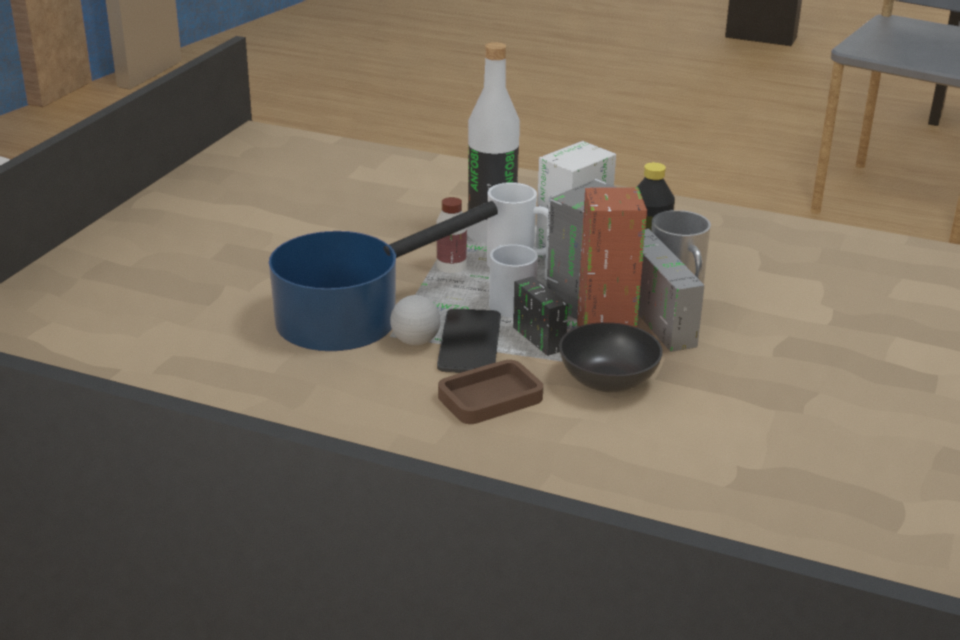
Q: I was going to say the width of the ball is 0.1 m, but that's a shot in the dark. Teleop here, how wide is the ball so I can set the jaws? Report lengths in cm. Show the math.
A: Distance from the camera ≈ 171.7 cm
Opposite edges: (391, 320), (440, 320)
Apparent size = 440 - 391 = 49 px
Focal length ≈ 1310 px
Physical size = distance from the camera × apparent size / focal length = 171.7 × 49 / 1310 = 6.4 cm
